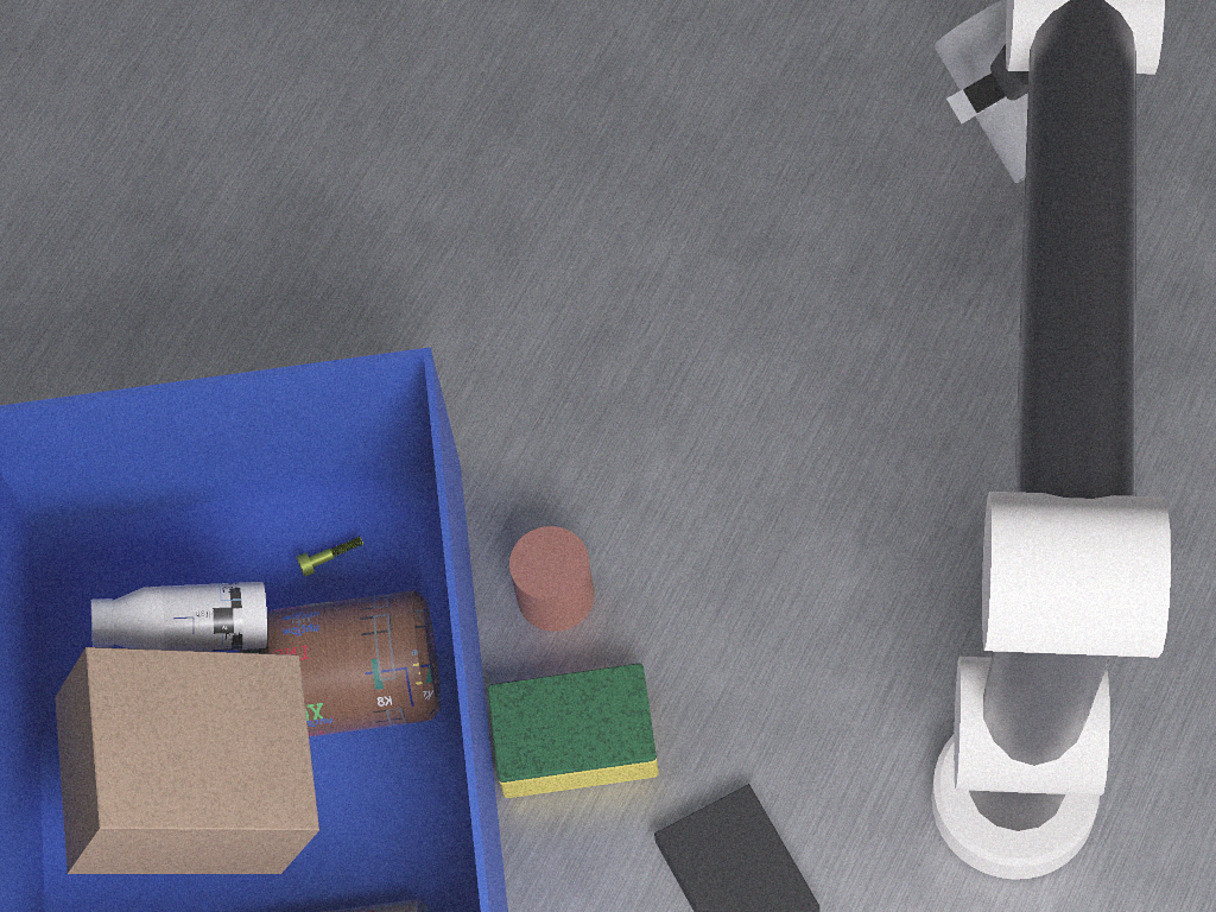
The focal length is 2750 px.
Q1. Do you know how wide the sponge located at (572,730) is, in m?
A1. 0.1

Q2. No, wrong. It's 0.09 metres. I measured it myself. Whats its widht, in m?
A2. 0.09

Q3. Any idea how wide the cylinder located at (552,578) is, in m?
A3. 0.04

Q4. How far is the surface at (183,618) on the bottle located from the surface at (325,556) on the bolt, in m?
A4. 0.15

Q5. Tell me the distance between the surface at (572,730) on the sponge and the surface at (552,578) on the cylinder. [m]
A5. 0.09

